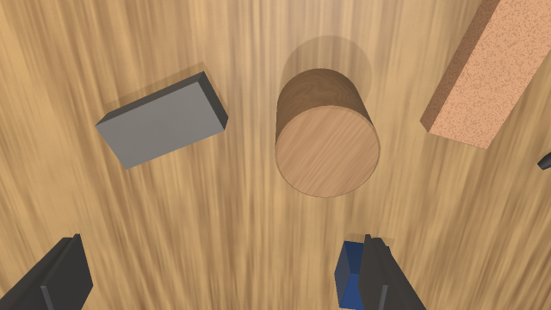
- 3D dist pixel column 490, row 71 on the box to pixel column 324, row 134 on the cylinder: 109 millimeters
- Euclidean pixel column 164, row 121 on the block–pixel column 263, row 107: 65 millimeters
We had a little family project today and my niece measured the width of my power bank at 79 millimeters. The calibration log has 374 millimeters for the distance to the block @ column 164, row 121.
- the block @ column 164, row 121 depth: 374 millimeters
